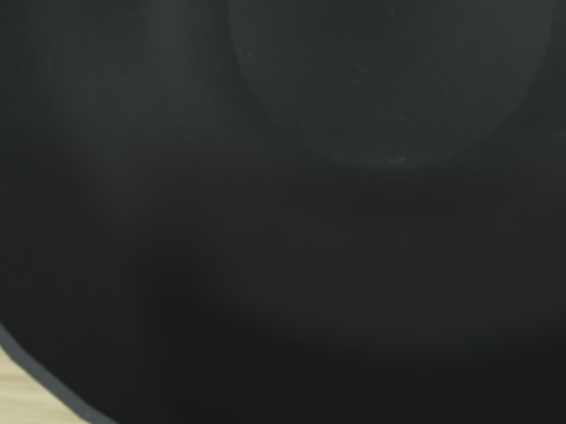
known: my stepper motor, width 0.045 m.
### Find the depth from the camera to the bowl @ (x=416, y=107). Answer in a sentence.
Seen from the camera, the bowl @ (x=416, y=107) lies at a depth of 0.184 m.

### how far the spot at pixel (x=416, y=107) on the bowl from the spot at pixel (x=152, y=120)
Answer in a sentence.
The vector from the spot at pixel (x=416, y=107) on the bowl to the spot at pixel (x=152, y=120) has a length of 0.061 m.

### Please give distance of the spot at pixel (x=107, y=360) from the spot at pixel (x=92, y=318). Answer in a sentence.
Measured in 3D, the distance from the spot at pixel (x=107, y=360) to the spot at pixel (x=92, y=318) is 0.009 m.

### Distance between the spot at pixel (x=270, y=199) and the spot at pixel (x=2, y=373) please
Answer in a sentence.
In the real scene, the spot at pixel (x=270, y=199) and the spot at pixel (x=2, y=373) are separated by 0.086 m, point to point.

